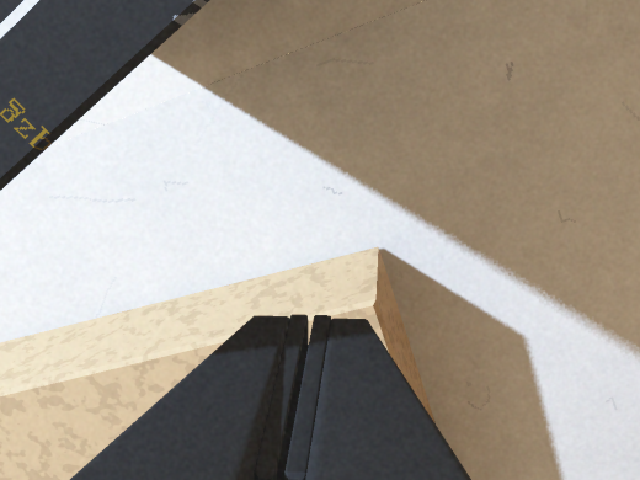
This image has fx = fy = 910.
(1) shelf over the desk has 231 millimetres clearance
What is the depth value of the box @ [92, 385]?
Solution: Estimated at 180 millimetres.
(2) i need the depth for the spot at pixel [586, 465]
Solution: Looks like 208 millimetres.
